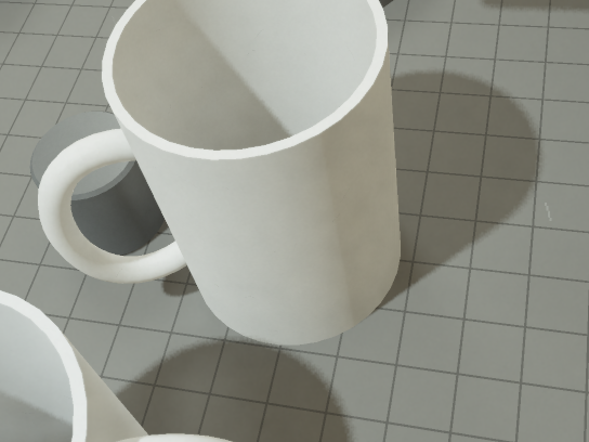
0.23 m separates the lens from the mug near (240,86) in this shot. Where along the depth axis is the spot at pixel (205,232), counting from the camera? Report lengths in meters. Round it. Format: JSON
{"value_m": 0.19}
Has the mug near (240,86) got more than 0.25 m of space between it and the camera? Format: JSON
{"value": false}
